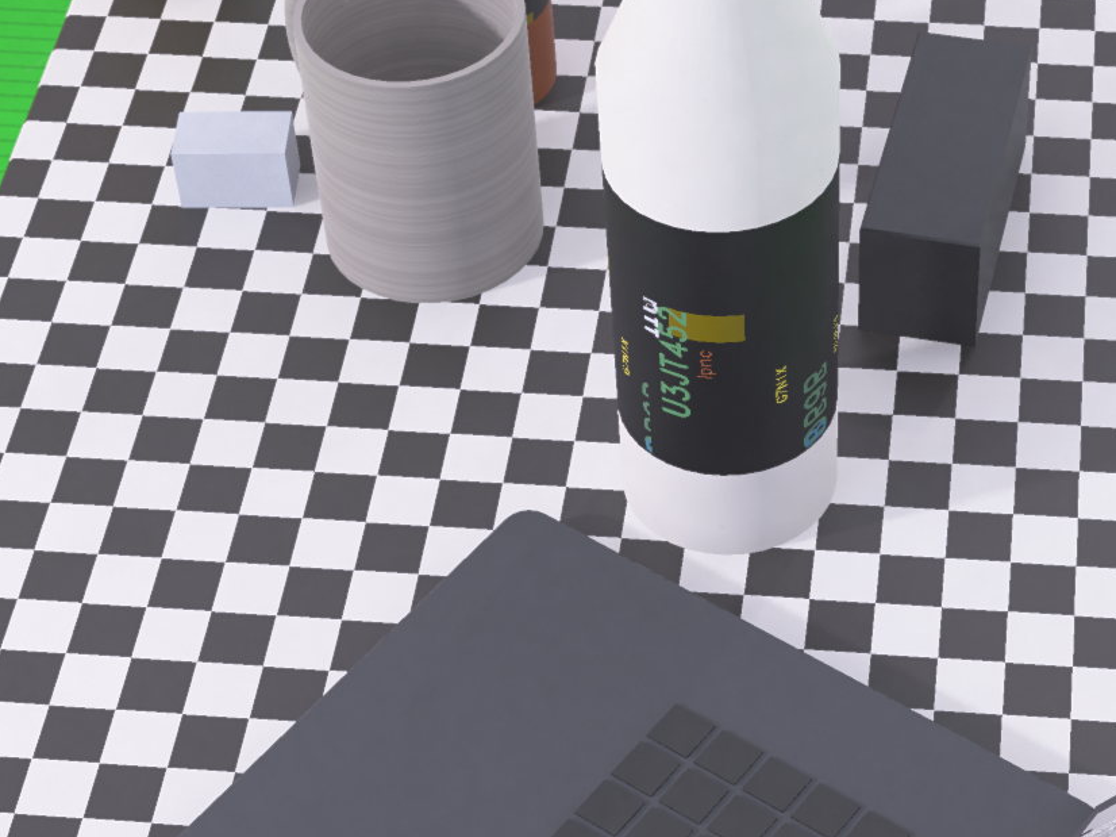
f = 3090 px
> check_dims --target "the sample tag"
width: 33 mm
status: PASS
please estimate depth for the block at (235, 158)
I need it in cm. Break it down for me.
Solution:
Physical span ≈ 4.8 cm
Edges: (172, 160), (299, 158)
Span in the image = √((299 − 172)² + (160 − 158)²) = 127 px
Depth = focal length × physical span / span in the image = 3090 × 4.8 / 127 = 116.8 cm
